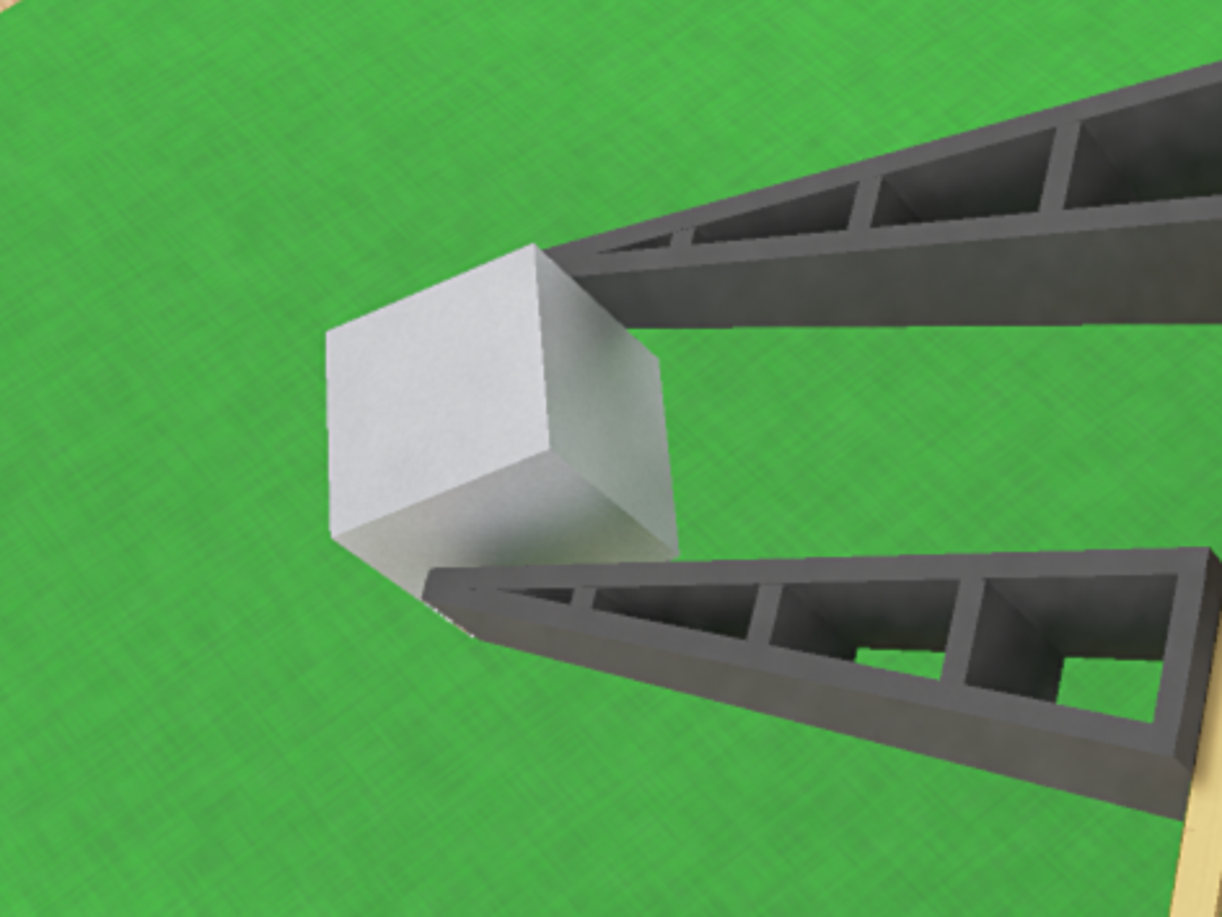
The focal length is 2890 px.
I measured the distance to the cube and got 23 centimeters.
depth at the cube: 23 centimeters
